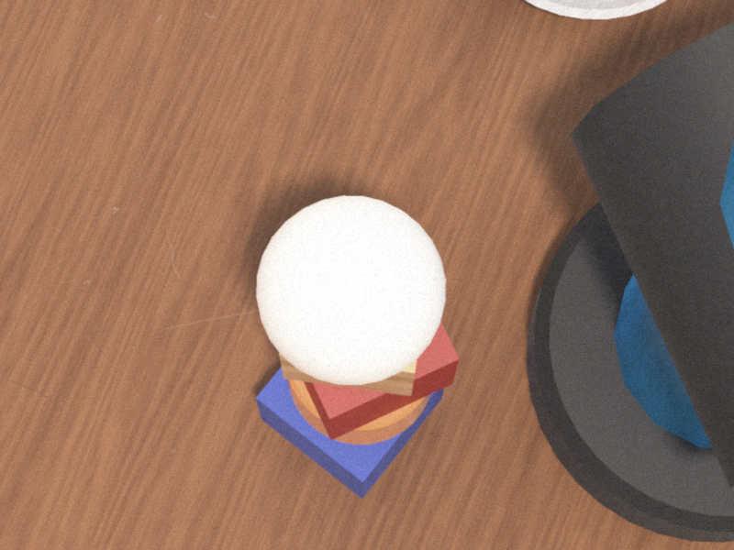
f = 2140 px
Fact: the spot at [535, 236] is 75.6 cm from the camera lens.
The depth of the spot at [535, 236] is 75.6 cm.
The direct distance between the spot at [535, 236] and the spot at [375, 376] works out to 21.3 cm.
